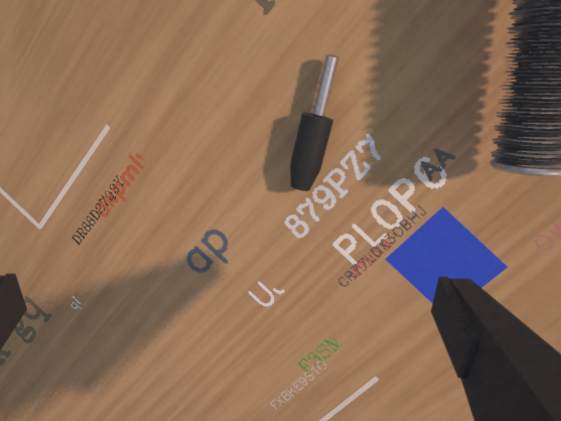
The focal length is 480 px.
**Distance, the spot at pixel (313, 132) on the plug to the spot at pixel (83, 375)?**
around 14.4 centimetres

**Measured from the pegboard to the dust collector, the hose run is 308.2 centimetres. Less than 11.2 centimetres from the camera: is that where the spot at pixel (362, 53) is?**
no

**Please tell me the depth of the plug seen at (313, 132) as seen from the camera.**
around 14 centimetres

